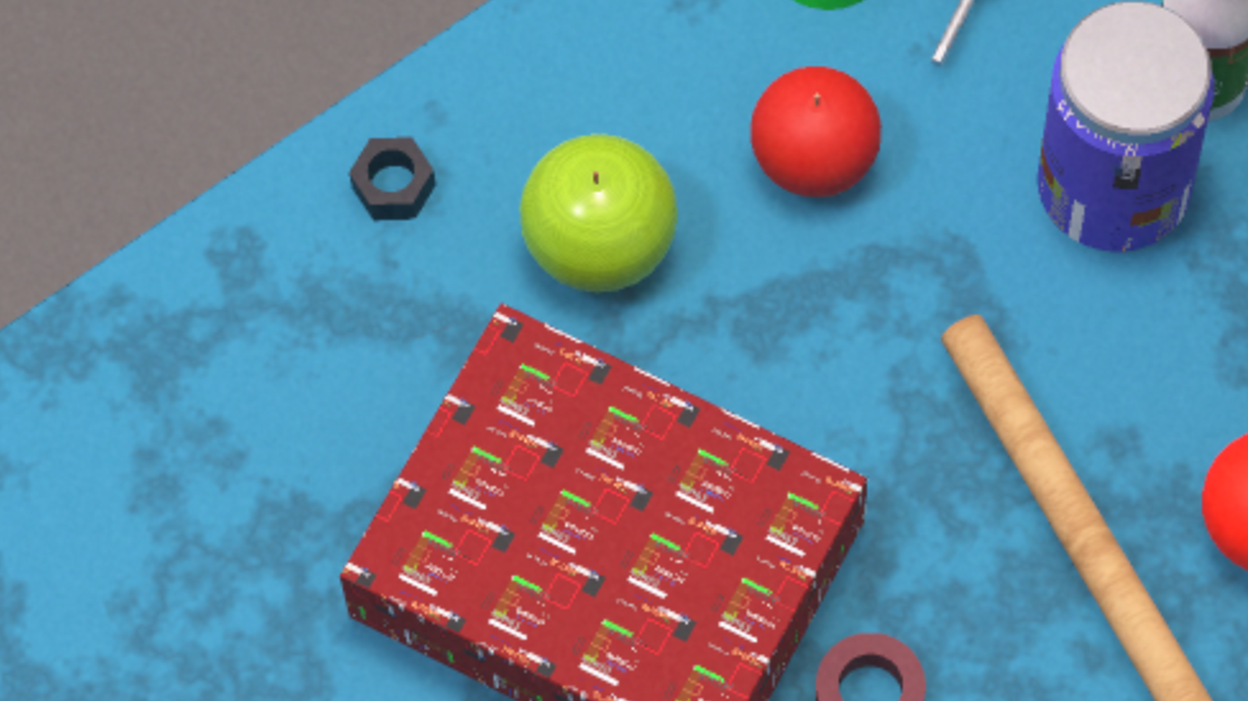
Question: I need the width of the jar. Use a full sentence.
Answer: For the jar, the width is 0.08 meters.

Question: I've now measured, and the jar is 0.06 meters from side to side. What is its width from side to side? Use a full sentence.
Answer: Edge to edge, the jar spans 0.06 meters.

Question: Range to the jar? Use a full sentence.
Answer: Seen from the camera, the jar lies at a depth of 1.56 meters.

